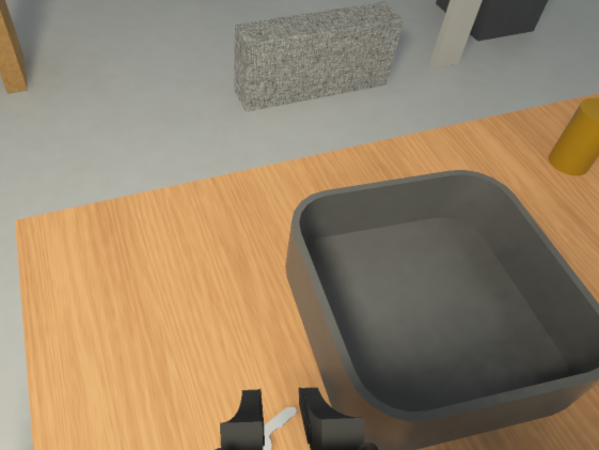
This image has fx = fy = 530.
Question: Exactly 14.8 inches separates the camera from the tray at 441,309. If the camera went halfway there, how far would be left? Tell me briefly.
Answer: It works out to 7.4 inches.

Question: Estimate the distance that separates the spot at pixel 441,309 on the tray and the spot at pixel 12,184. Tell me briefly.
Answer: Straight line: 68.9 inches.

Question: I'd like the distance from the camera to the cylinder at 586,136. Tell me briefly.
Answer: The camera is 17.9 inches from the cylinder at 586,136.

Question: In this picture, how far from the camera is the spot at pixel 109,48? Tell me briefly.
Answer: That's 91 inches.

